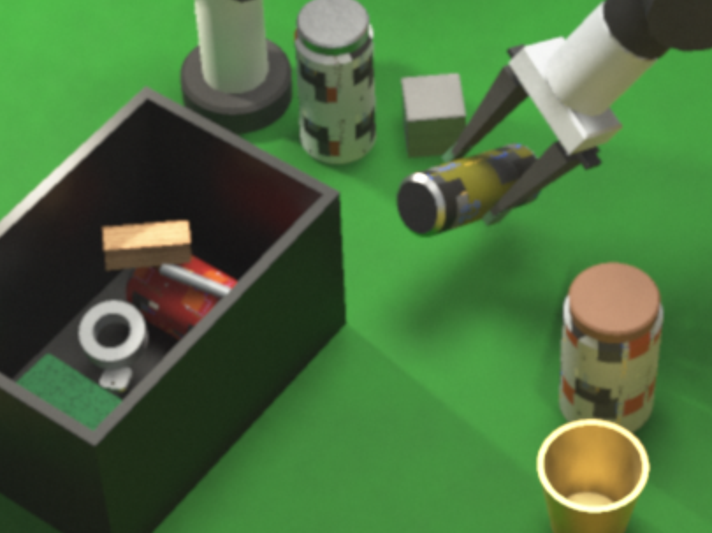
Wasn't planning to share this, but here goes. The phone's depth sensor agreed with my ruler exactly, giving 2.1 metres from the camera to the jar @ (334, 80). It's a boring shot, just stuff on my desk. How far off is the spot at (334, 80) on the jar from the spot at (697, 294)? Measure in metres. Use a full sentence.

As the crow flies, the spot at (334, 80) on the jar to the spot at (697, 294) is 0.36 m.

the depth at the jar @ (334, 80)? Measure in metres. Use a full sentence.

Relative to the camera, the jar @ (334, 80) sits at a depth of 2.1 m.

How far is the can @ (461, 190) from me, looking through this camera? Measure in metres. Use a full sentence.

The can @ (461, 190) has a depth from the camera of 1.98 m.

